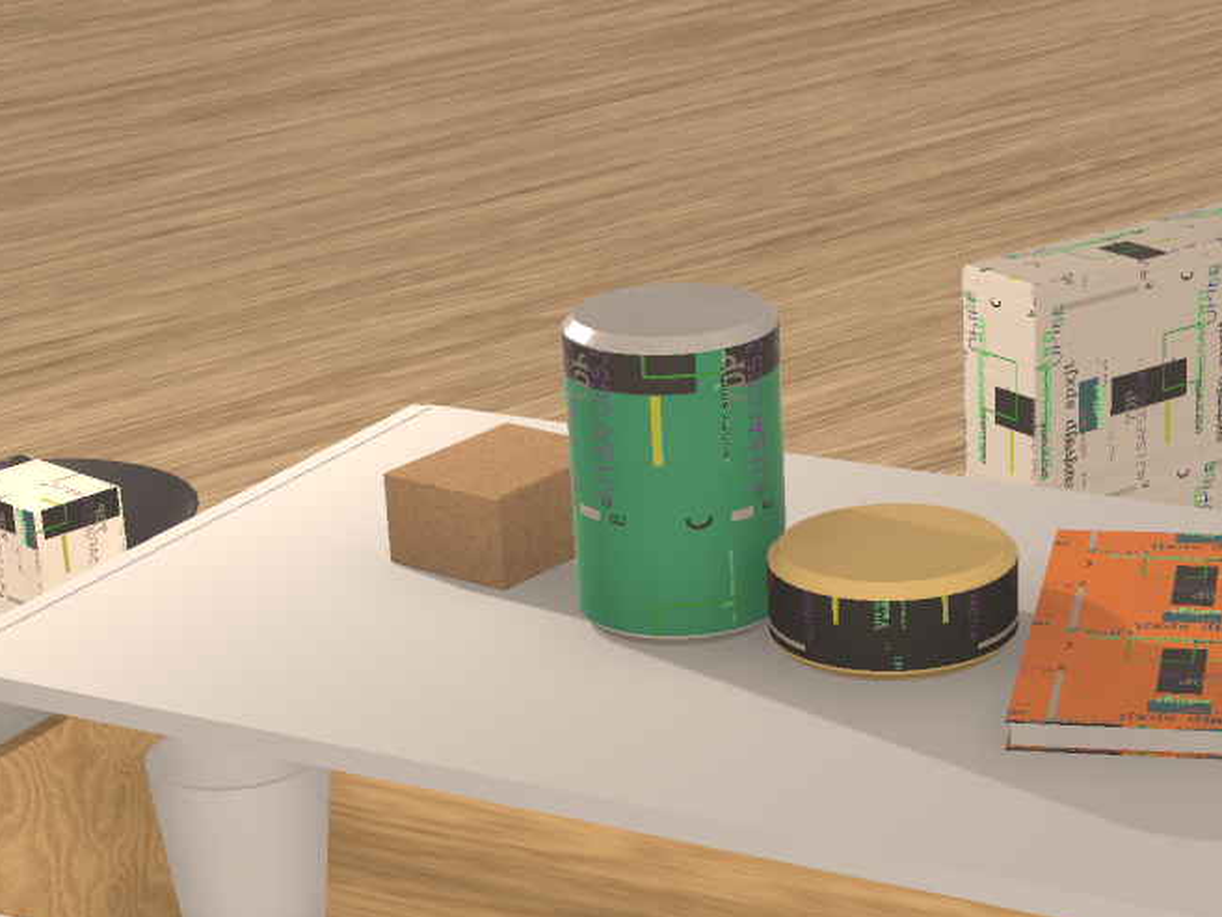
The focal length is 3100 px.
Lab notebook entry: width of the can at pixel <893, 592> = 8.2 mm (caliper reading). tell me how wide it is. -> Roughly 8.2 centimeters. The 8.2 mm figure must have the wrong number or unit.
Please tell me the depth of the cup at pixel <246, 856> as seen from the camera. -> 111.5 centimeters
